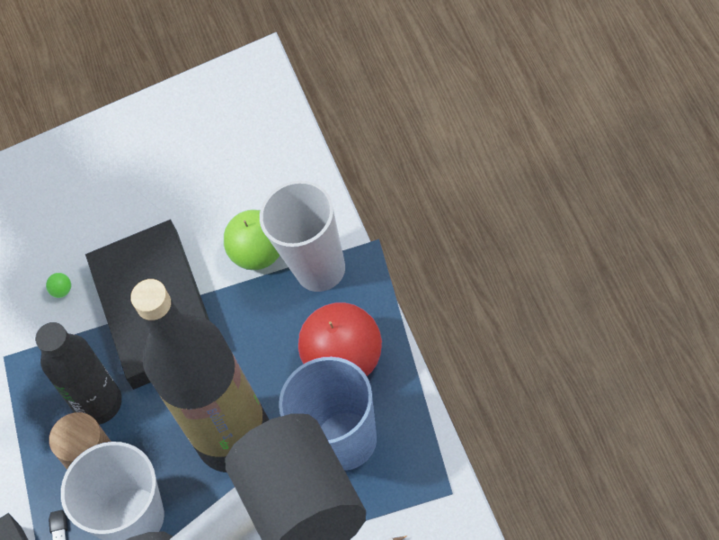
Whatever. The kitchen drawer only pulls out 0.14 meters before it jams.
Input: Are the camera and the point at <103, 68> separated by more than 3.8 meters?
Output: no
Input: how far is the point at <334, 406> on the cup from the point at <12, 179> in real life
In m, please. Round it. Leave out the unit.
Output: 0.5
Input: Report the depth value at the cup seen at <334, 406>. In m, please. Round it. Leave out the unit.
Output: 2
